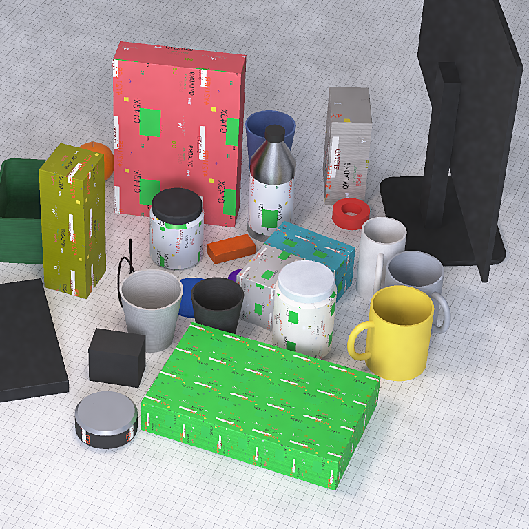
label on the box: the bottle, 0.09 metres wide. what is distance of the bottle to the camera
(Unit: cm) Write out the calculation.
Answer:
True size = 9.0 cm (as stated)
Edges: (249, 182), (294, 184)
Size in the image = sqrt((294 - 249)^2 + (184 - 182)^2) = 45 px
Focal length: about 1730 px
Distance = focal length * true size / size in the image = 1730 * 9.0 / 45 = 346.0 cm
